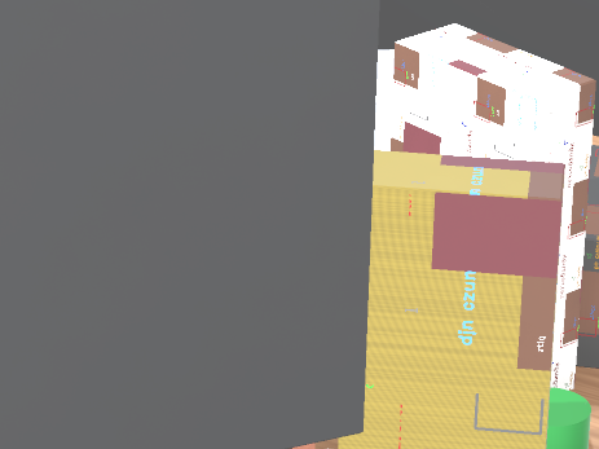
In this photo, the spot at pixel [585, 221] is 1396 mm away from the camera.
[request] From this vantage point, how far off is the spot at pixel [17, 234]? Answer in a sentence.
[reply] The distance from the camera to the spot at pixel [17, 234] is 978 mm.
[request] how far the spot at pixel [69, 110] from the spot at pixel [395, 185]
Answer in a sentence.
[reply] Taking depth into account, the spot at pixel [69, 110] and the spot at pixel [395, 185] are 278 mm apart.
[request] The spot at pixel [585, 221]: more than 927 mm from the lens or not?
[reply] yes
